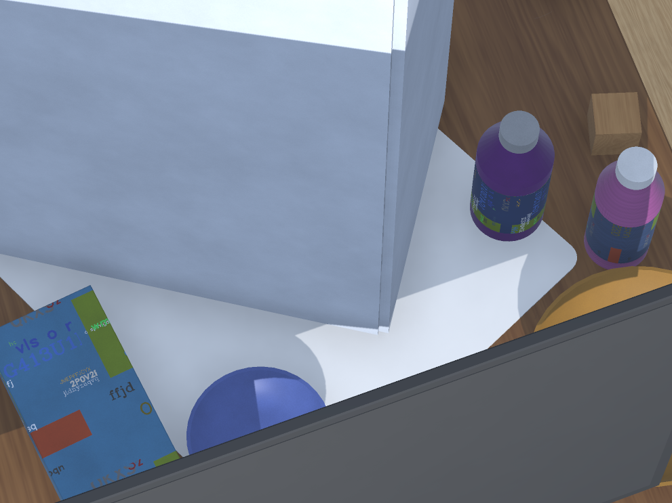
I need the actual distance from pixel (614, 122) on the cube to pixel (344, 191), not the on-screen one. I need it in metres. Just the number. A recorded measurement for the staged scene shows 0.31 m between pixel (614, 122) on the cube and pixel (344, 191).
0.31

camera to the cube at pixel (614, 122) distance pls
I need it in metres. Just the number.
1.65

